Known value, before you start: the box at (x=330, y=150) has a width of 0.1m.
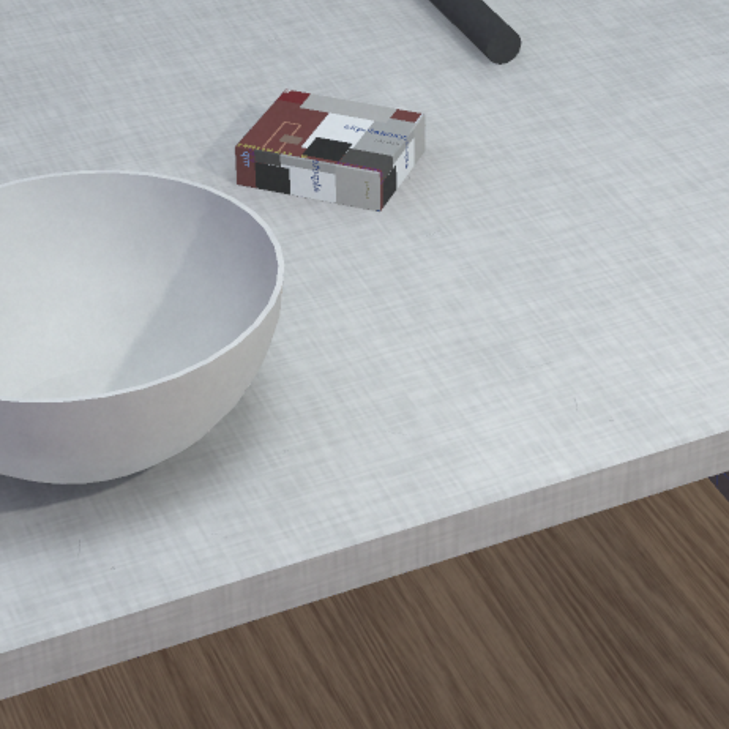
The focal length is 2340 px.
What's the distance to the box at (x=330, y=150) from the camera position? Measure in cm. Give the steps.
Actual span ≈ 10.0 cm (your figure)
Edge pixels: (246, 134), (413, 164)
Apparent span = sqrt((413 - 246)^2 + (164 - 134)^2) = 170 px
Distance = focal length * actual span / apparent span = 2340 * 10.0 / 170 = 137.6 cm
